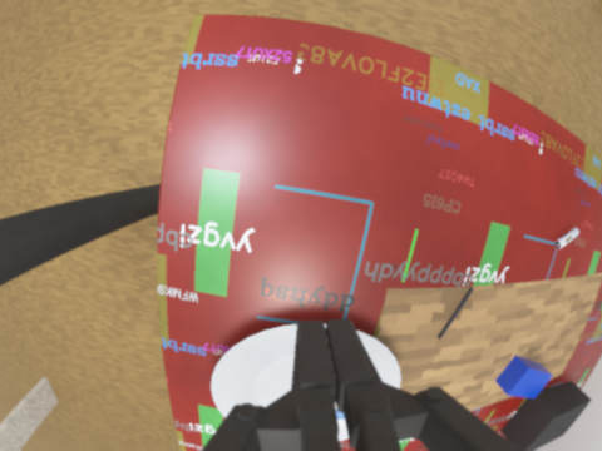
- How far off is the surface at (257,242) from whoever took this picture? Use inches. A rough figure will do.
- 8 inches
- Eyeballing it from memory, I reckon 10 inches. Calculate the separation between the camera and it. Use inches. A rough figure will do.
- 8 inches
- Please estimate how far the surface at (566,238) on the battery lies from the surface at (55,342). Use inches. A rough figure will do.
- 76 inches
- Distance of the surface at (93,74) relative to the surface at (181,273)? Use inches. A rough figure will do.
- 42 inches
